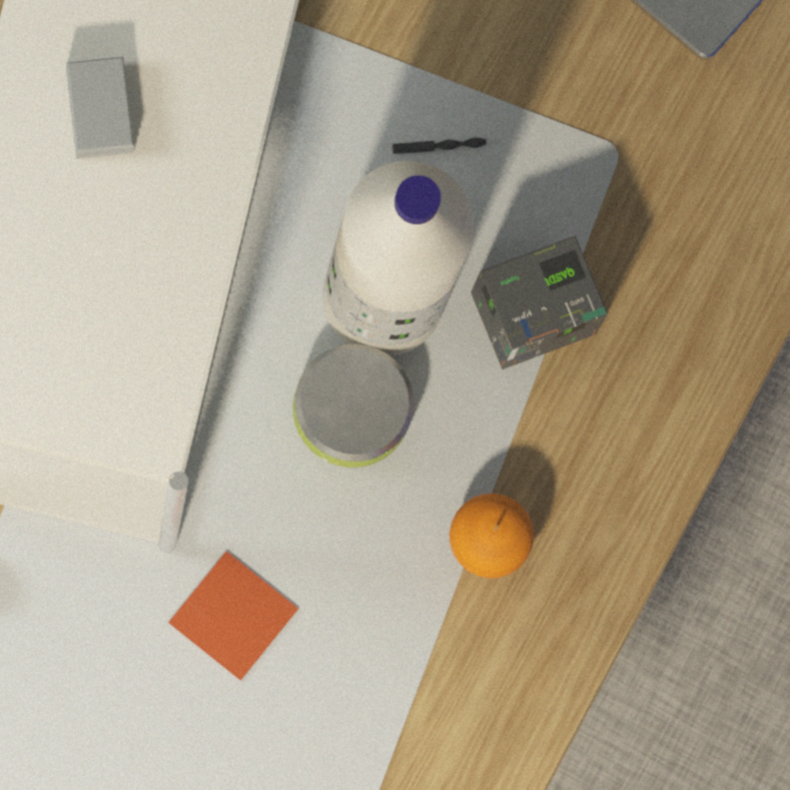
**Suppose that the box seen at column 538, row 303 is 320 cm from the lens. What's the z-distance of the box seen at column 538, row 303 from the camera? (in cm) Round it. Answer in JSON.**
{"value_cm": 320}

